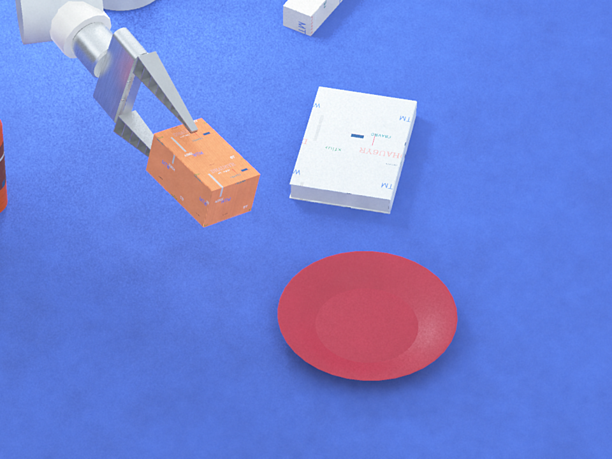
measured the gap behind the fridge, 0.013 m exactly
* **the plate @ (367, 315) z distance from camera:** 3.91 m.
